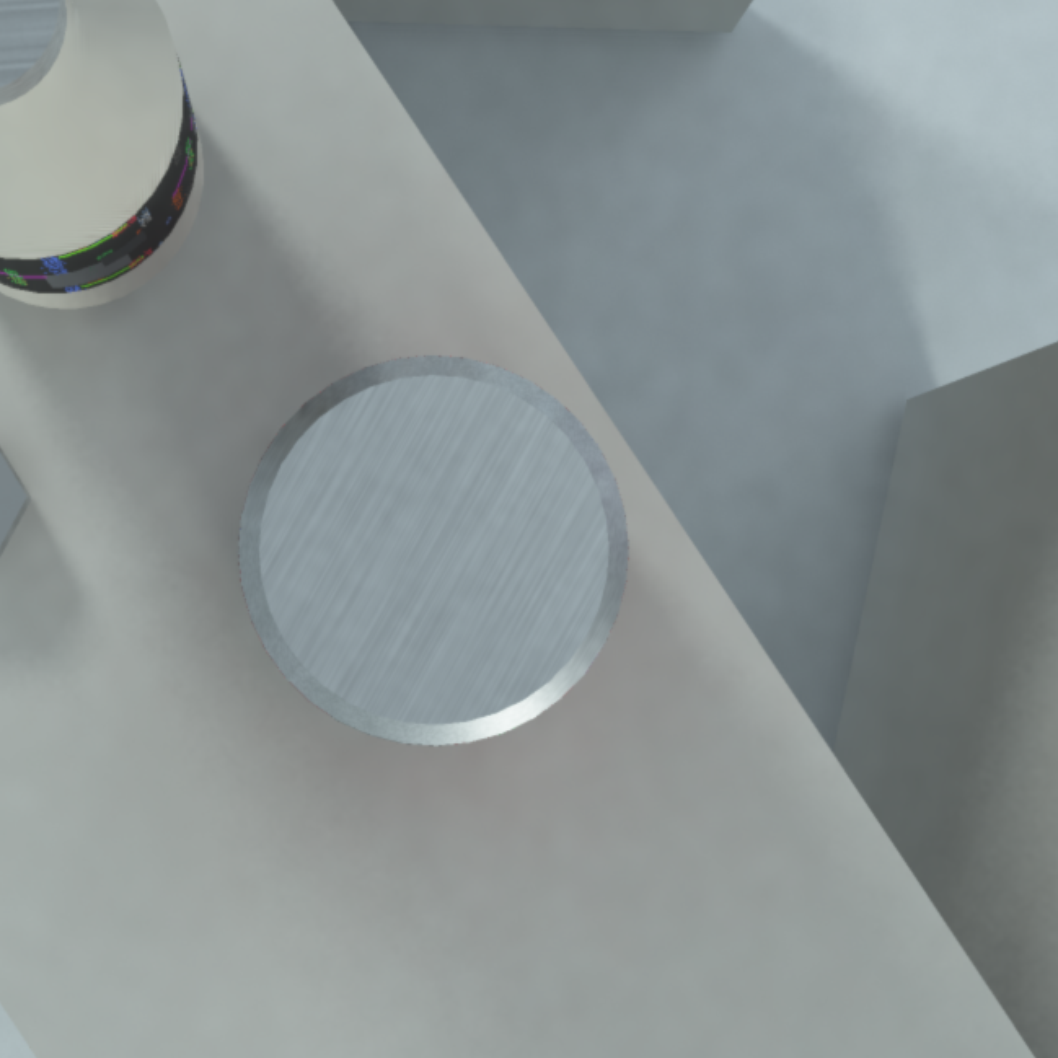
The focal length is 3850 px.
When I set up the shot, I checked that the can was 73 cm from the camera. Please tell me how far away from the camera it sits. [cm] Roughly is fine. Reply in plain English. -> Along the camera's viewing axis, the can is 73 cm out.
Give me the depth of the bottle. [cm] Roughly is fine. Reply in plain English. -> The bottle sits 64 cm from the camera.
